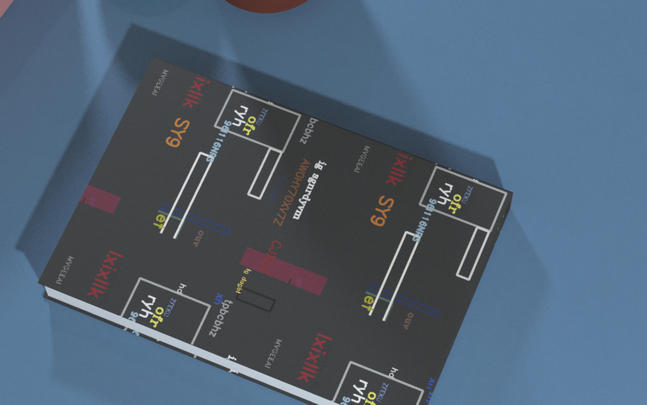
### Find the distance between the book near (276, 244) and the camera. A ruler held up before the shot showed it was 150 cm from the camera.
150 cm

